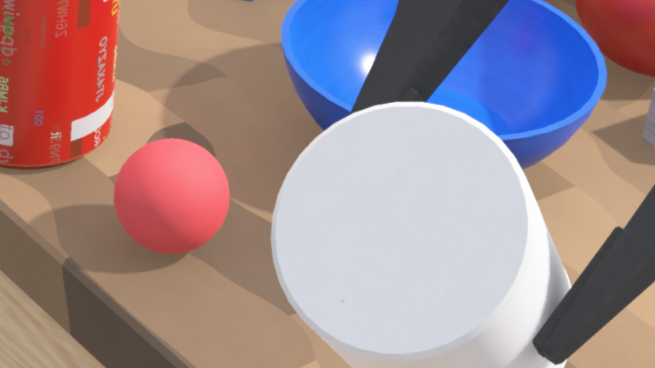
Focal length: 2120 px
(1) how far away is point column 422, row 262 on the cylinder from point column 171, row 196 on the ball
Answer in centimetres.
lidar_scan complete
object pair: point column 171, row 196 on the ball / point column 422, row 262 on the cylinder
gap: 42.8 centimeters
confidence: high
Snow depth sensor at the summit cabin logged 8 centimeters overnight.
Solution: I get 42.8 centimeters.
